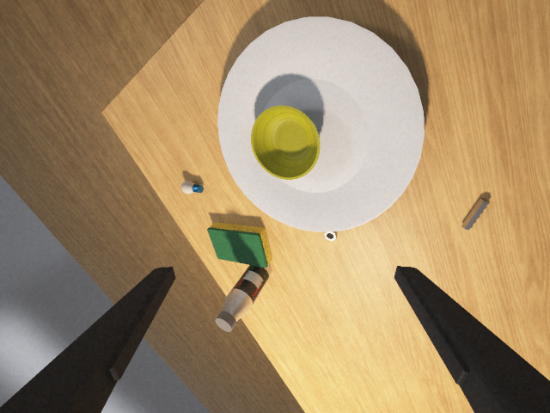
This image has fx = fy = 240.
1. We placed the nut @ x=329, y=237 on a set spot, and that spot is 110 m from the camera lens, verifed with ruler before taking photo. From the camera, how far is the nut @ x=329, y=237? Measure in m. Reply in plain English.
It looks closer to 0.358 m, so I'd double-check that 110 m.
